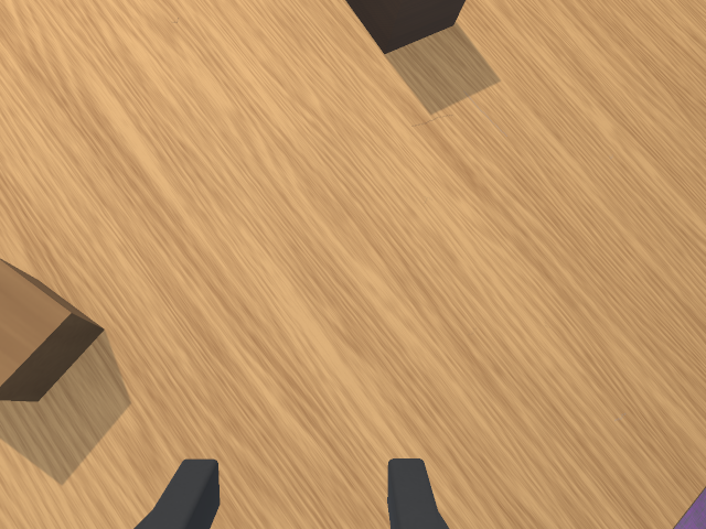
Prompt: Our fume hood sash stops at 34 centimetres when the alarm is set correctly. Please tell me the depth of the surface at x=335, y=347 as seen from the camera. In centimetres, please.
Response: The depth is 20.3 centimetres.

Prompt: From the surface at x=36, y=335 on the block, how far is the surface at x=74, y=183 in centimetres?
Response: It comes to 8 centimetres.

